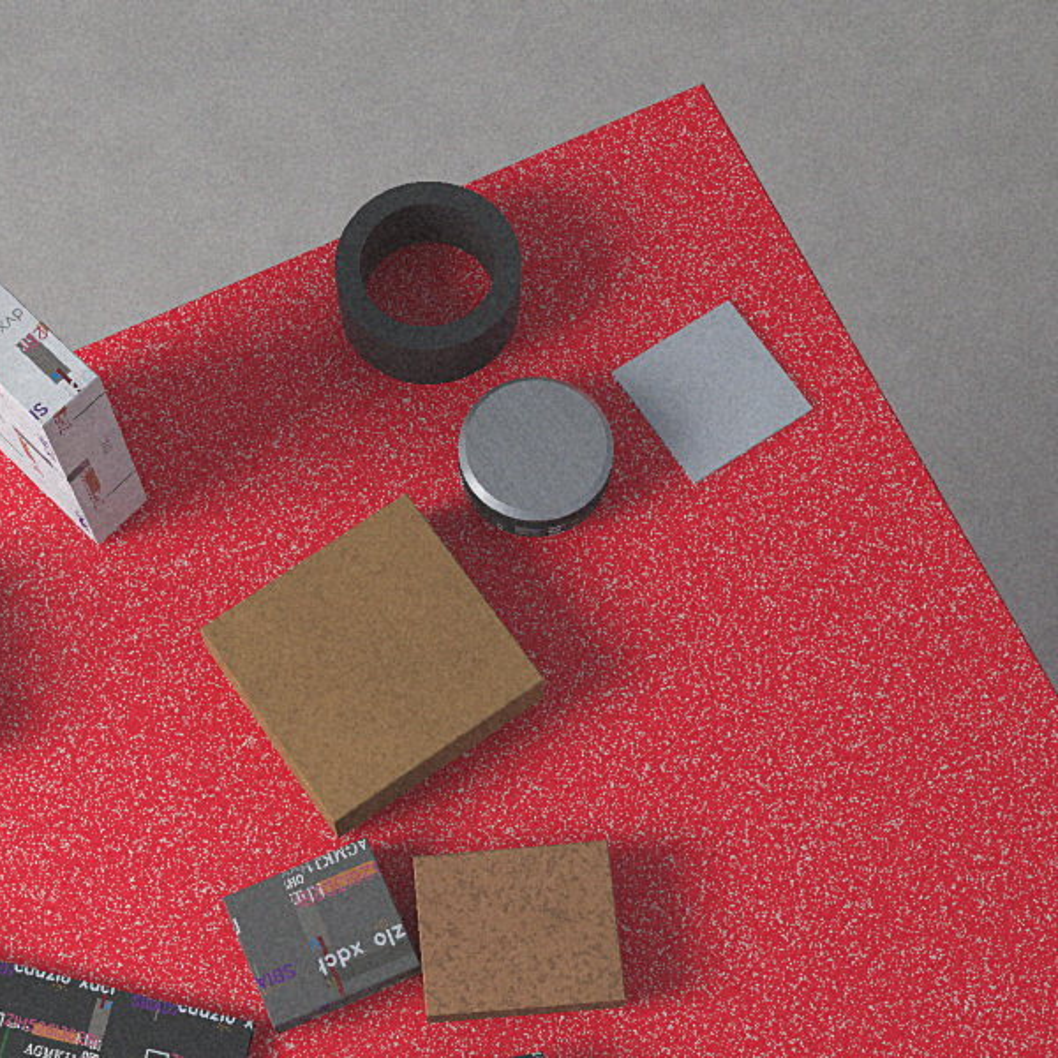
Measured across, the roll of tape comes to 10cm.
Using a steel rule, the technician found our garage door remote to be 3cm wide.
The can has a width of 8cm.
